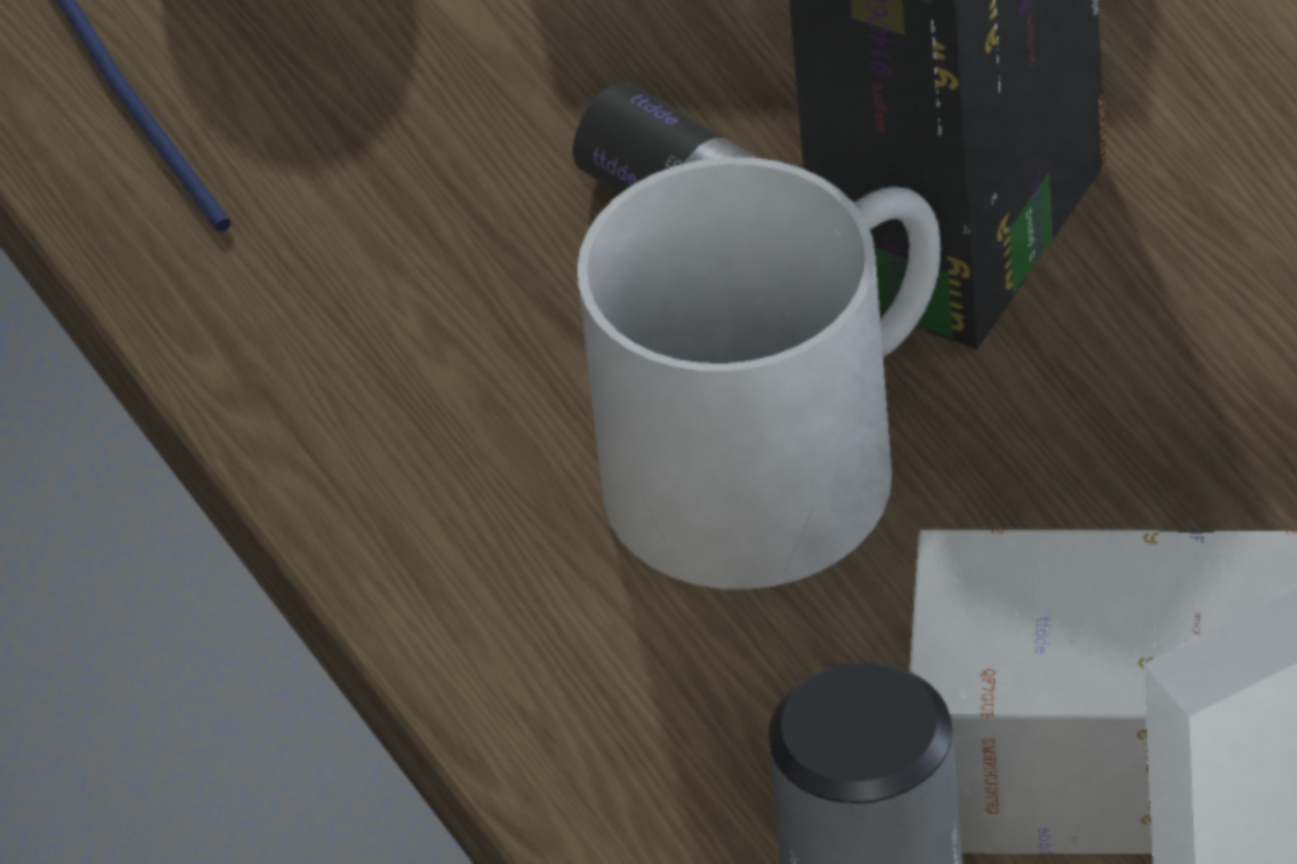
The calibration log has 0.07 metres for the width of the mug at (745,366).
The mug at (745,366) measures 0.07 metres across.
